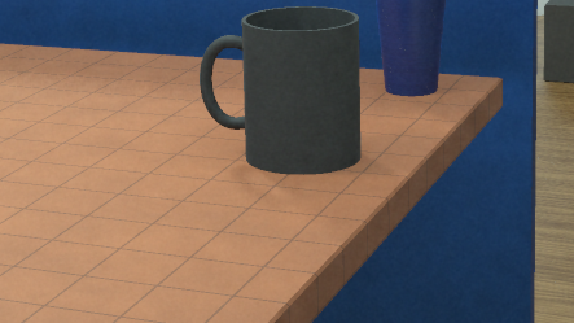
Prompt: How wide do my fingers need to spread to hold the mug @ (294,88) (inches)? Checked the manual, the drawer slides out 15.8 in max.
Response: 5 in

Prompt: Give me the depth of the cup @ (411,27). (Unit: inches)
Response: 54.5 in

